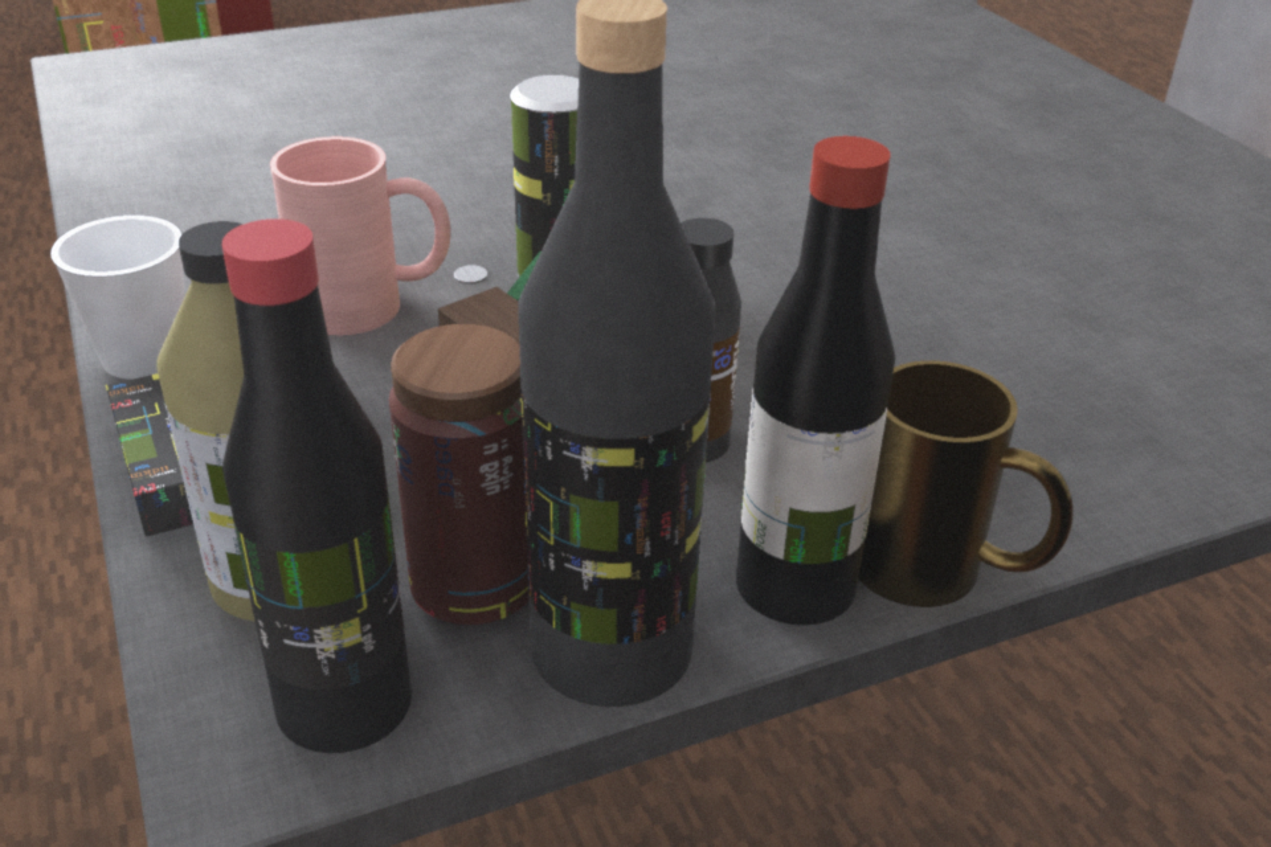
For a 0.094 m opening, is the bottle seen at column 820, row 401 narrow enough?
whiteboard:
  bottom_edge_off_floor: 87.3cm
Yes.
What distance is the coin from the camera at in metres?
~0.878 m.
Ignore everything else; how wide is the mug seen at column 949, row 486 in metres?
~0.089 m.
